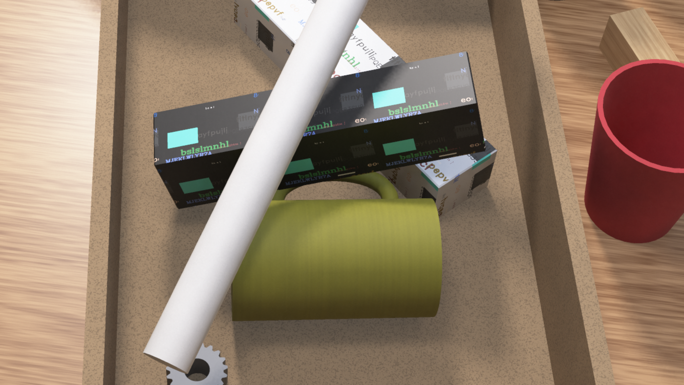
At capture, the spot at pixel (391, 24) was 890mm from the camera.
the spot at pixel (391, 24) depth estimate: 890mm
